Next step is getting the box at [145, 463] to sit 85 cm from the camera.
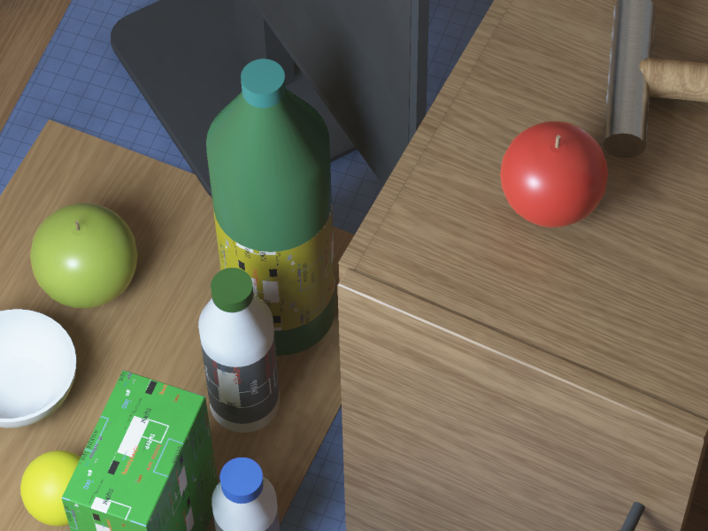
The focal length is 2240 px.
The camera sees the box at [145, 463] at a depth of 154 cm.
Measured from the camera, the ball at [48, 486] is 165 cm away.
